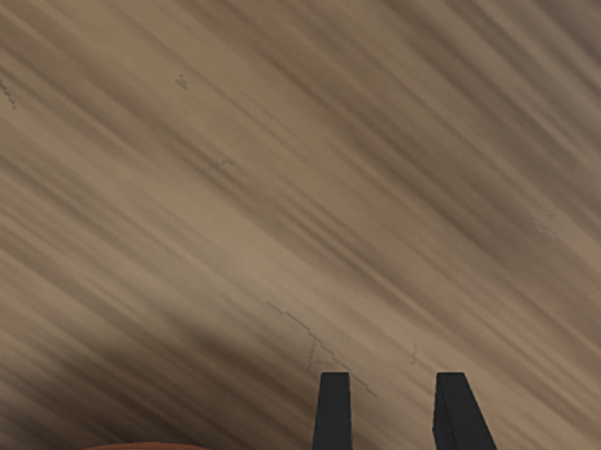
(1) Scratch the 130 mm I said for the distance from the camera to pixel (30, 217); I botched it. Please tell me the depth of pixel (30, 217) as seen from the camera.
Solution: 146 mm
